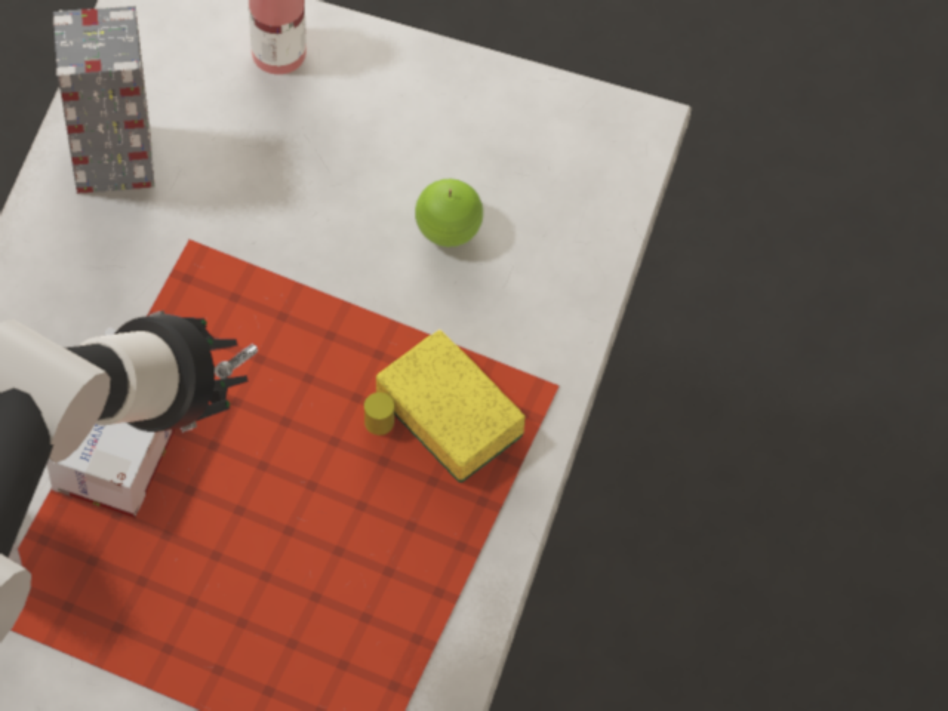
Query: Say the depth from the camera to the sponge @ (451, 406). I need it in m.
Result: 2.6 meters.
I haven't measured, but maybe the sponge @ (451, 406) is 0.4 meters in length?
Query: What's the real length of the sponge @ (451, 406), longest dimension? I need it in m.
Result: 0.1 meters.
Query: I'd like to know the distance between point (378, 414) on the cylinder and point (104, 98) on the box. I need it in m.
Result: 0.3 meters.
